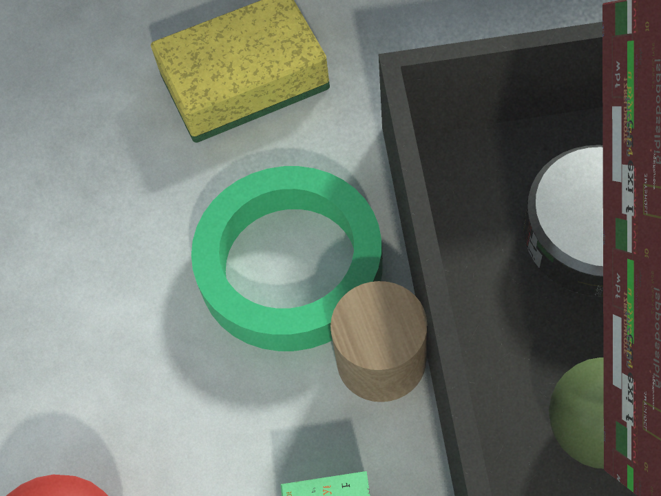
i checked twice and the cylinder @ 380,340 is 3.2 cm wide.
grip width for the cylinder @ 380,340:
3.2 cm
